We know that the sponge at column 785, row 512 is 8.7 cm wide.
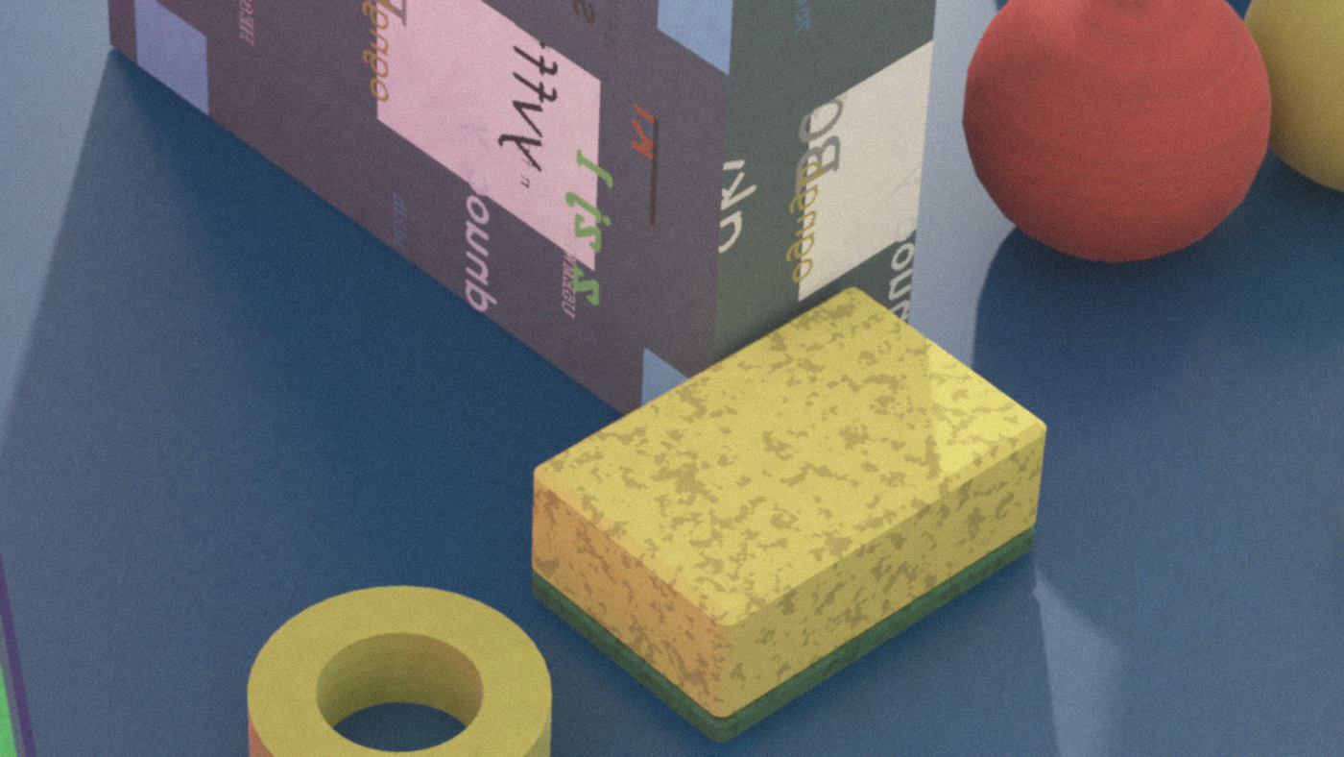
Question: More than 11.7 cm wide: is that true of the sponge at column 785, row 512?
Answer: Nope.

